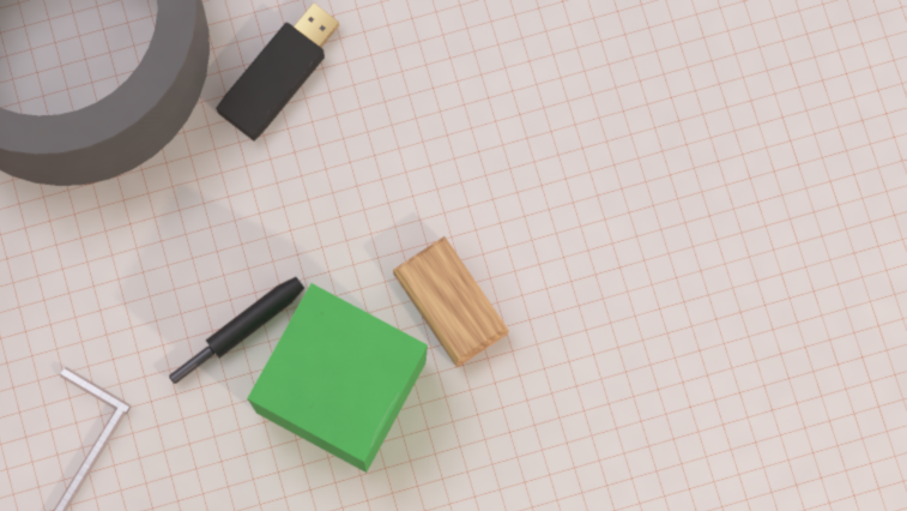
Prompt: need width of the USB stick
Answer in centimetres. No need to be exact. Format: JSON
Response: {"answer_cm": 2}

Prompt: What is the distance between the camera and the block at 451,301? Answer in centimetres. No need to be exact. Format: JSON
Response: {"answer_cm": 69}

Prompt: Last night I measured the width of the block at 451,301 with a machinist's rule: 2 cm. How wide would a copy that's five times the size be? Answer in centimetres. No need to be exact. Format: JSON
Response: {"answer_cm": 10}

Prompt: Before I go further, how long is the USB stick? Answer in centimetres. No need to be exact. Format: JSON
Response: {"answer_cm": 5}

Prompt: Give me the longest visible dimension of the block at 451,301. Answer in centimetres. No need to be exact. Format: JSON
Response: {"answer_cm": 4}

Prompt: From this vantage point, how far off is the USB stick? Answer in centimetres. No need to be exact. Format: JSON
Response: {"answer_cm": 65}

